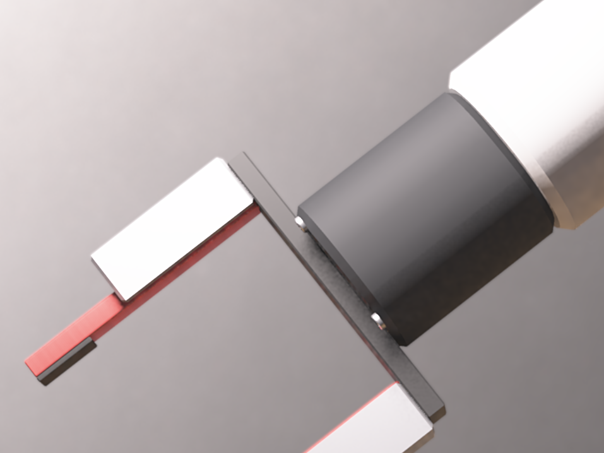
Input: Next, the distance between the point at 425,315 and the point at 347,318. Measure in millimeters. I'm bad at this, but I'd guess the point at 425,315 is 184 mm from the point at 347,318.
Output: 24 mm
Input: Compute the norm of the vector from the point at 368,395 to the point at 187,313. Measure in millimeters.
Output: 123 mm
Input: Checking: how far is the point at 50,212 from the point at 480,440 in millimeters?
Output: 298 mm
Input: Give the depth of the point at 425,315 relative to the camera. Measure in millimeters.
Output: 826 mm
